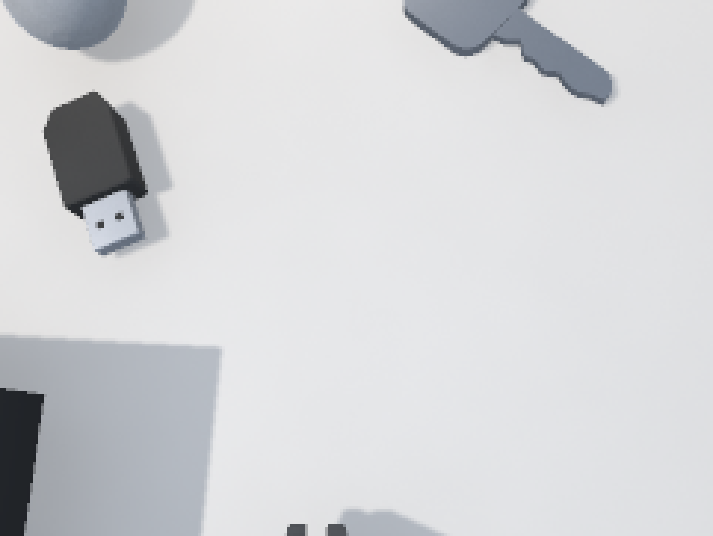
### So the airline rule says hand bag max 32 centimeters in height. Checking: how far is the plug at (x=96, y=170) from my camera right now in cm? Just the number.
15.2

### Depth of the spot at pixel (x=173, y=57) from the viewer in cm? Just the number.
17

